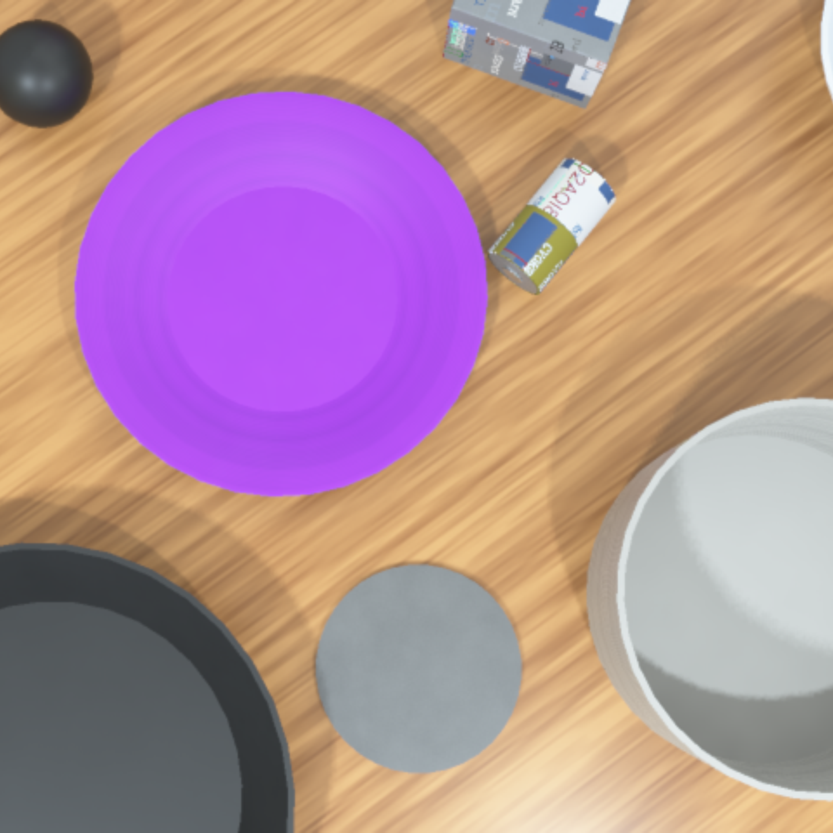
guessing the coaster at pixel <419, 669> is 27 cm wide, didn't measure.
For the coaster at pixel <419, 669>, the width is 10 cm.
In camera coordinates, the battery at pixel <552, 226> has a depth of 70 cm.
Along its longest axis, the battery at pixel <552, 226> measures 7 cm.
